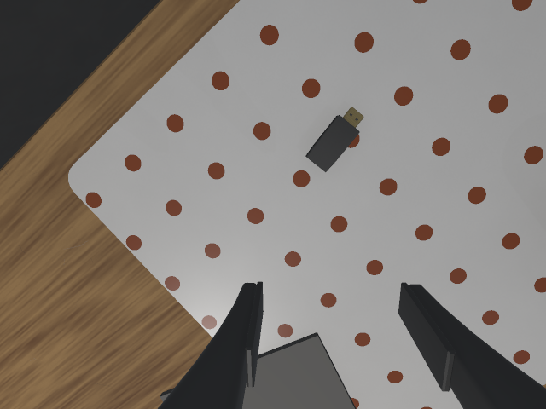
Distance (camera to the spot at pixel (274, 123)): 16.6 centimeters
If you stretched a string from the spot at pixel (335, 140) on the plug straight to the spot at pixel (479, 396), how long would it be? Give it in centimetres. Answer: 11.7 centimeters
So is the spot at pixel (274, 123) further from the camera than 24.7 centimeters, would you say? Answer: no
